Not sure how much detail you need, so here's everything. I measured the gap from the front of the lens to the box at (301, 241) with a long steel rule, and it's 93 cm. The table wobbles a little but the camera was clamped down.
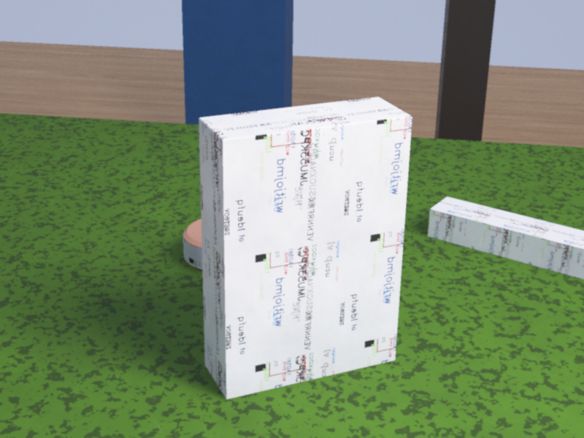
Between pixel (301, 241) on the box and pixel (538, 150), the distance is 85.8 cm.
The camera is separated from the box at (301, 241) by 93 cm.
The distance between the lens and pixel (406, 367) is 102.8 cm.
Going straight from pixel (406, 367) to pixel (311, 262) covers 17.8 cm.
